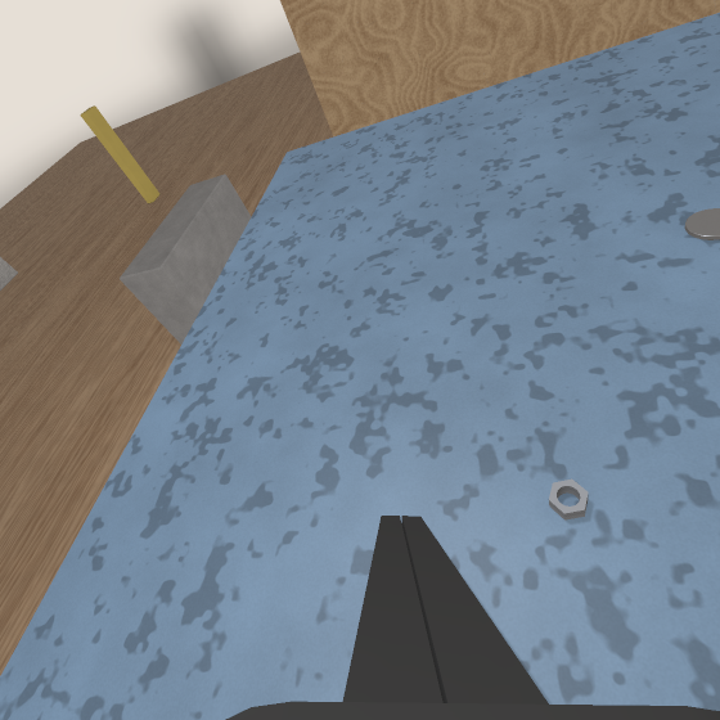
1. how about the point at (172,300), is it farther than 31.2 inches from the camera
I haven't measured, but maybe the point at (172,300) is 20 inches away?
Yep.
